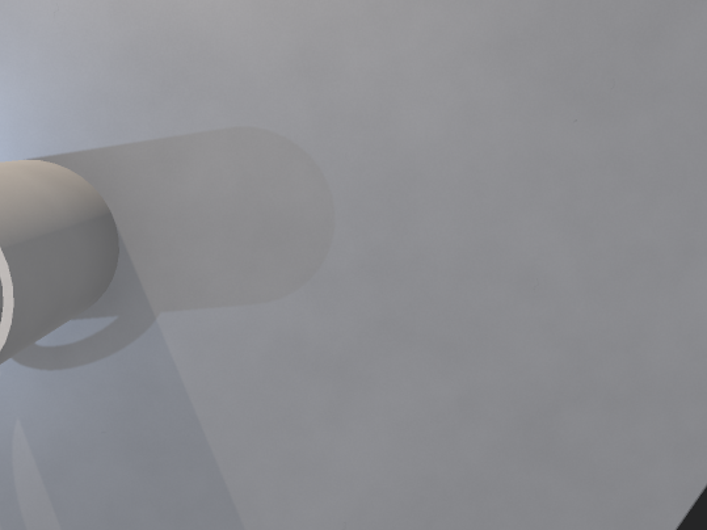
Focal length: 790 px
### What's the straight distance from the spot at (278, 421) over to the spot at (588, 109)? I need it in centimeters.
18.2 cm

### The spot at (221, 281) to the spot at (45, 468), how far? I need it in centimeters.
11.4 cm

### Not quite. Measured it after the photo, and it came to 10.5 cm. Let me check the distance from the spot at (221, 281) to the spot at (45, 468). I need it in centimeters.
10.5 cm

